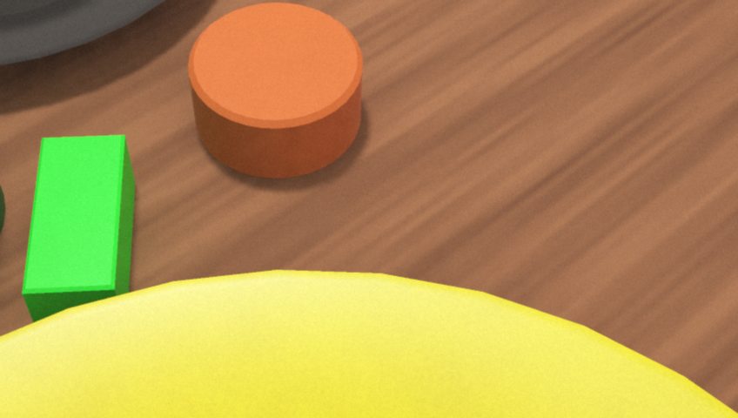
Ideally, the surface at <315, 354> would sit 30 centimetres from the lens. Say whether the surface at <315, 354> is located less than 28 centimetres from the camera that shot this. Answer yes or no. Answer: Yes
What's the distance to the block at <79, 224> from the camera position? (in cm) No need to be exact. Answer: 26
